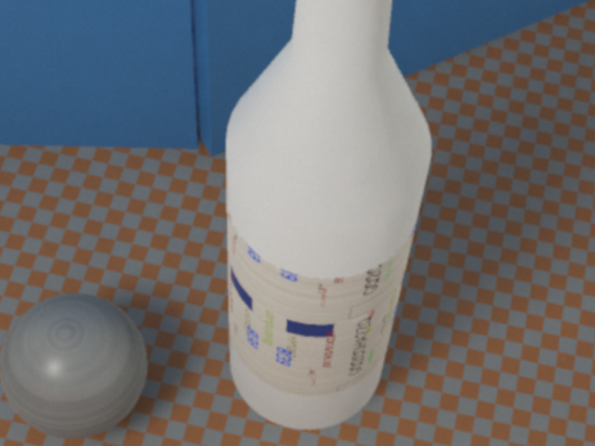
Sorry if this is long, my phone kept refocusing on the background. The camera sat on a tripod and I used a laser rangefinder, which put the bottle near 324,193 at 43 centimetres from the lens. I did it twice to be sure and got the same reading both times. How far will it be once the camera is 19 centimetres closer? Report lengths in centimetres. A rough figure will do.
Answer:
24 centimetres.
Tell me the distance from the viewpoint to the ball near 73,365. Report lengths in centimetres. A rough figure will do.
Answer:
54 centimetres.
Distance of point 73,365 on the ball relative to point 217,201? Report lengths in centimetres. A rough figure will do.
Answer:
15 centimetres.
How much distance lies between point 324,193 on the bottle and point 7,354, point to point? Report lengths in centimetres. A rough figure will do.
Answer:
20 centimetres.
